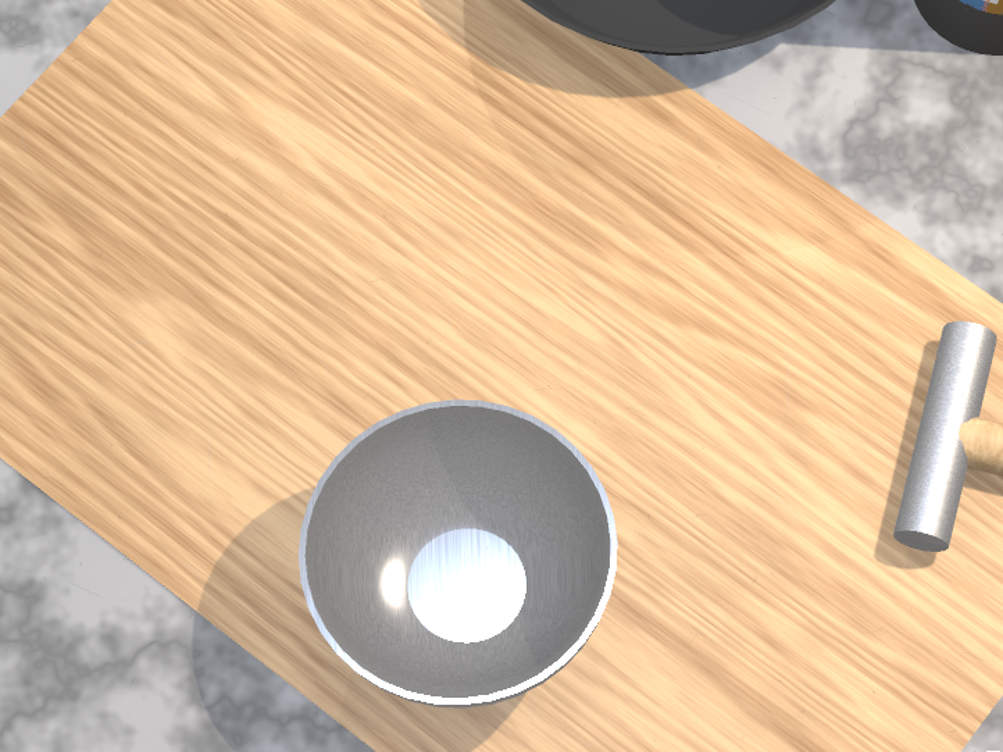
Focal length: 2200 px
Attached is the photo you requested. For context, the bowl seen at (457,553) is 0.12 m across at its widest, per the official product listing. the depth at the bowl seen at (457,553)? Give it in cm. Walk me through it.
Physical size ≈ 12.0 cm, as given
Opposite edges: (329, 466), (587, 638)
Size in the image = √((587 − 329)² + (638 − 466)²) = 310 px
Depth = focal length × physical size ÷ size in the image = 2200 × 12.0 ÷ 310 = 85.2 cm
